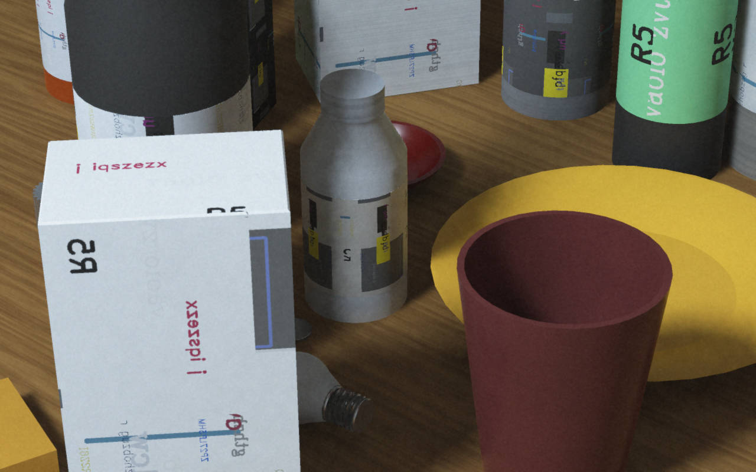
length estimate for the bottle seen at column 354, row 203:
12.4 centimetres
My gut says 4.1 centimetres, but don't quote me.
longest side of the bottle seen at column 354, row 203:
12.4 centimetres
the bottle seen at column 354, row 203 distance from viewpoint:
86.1 centimetres
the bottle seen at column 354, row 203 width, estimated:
5 centimetres
